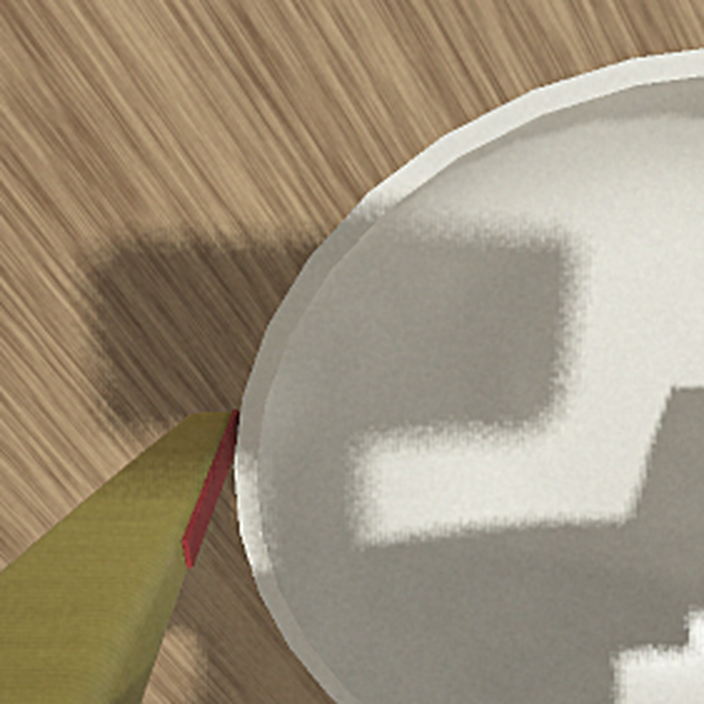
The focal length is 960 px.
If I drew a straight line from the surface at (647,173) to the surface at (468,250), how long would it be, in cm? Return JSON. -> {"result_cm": 2.9}
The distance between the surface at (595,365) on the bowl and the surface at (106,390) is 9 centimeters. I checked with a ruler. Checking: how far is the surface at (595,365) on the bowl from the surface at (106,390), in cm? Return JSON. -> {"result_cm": 9}
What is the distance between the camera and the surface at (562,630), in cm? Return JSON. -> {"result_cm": 18.4}
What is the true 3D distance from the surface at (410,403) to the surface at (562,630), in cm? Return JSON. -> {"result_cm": 5.5}
